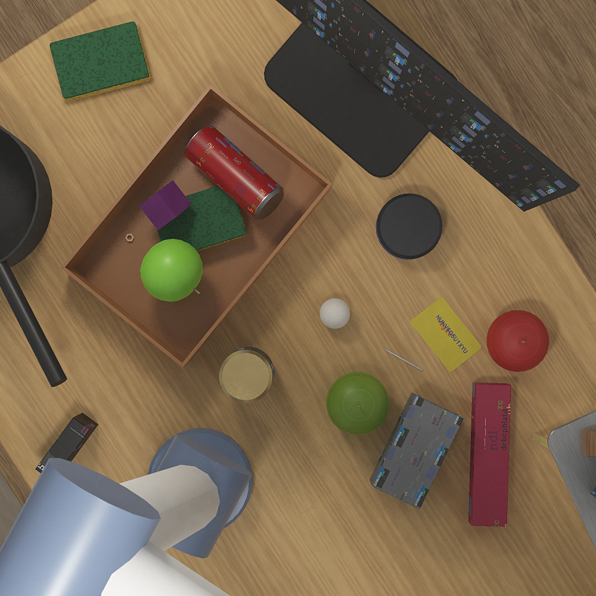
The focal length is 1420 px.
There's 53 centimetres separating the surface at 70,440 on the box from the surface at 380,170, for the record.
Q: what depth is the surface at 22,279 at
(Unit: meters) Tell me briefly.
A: The camera is 1.86 m from the surface at 22,279.
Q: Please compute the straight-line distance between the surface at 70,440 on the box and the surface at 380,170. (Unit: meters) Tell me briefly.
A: It comes to 0.53 m.
